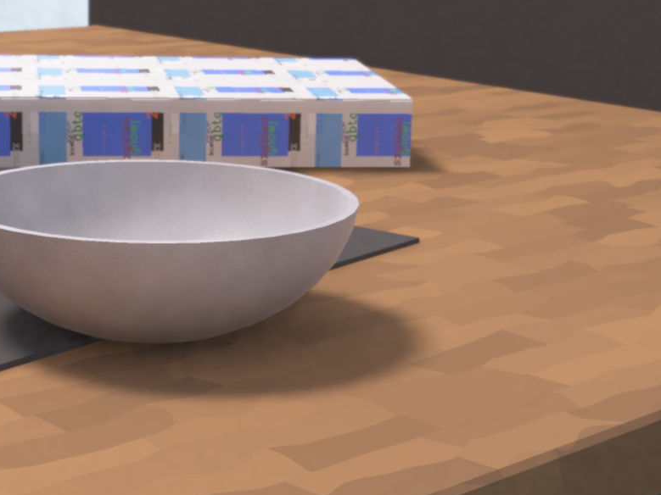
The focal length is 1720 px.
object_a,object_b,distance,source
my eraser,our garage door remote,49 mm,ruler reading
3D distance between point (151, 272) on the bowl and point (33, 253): 36 mm
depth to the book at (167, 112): 826 mm
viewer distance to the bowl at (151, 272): 500 mm
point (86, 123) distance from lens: 821 mm
